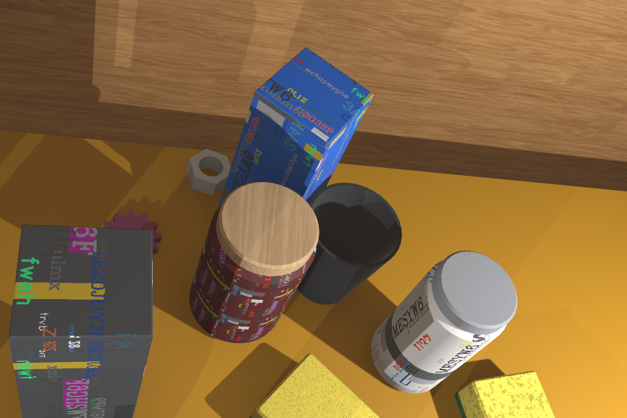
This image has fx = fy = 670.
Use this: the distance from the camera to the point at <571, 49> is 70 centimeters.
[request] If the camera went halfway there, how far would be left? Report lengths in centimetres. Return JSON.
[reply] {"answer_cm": 35}
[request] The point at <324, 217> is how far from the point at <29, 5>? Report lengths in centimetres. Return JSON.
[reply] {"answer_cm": 32.2}
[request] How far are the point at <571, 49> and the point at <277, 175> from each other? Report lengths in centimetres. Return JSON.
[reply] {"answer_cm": 41.4}
